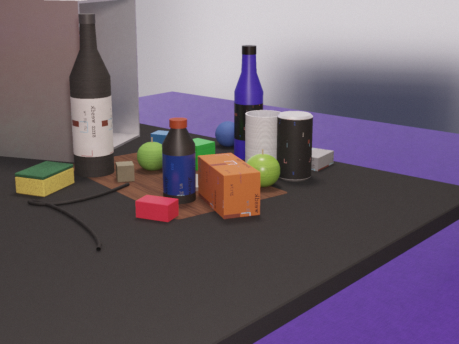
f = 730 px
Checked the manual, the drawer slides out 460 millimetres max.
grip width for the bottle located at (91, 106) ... 74 millimetres
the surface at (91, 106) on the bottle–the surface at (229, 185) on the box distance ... 357 millimetres
